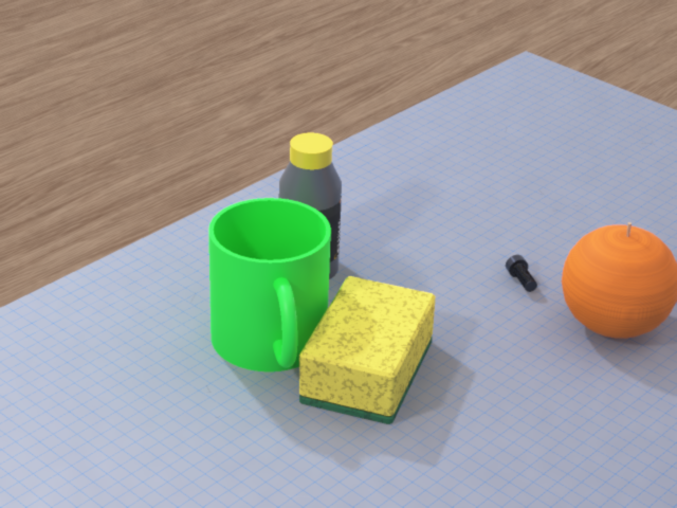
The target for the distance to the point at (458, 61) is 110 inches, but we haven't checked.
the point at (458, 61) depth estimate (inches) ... 139.9
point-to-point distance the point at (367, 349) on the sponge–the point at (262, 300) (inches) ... 3
